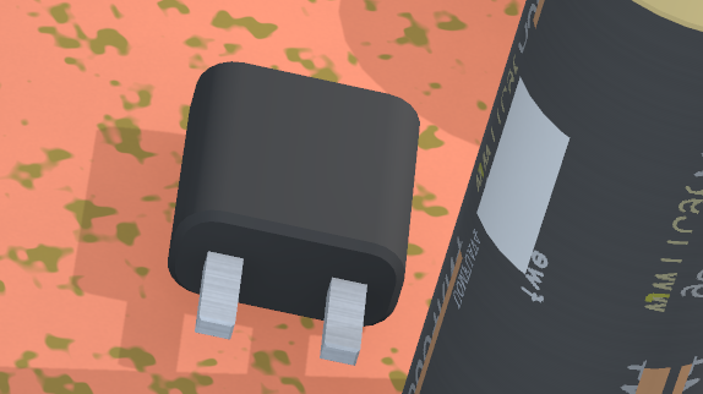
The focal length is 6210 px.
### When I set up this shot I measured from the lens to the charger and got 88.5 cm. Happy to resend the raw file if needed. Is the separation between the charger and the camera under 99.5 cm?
Yes.

